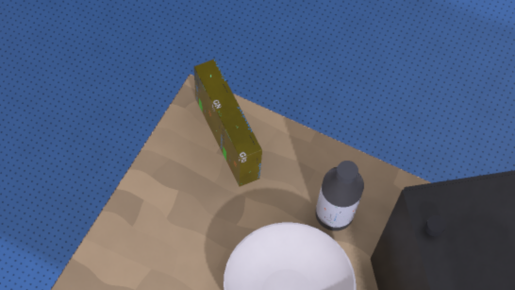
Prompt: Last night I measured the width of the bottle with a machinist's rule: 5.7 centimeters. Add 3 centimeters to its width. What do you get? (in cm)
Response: 8.7 centimeters

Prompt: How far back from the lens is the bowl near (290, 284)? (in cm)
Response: ~122.5 centimeters

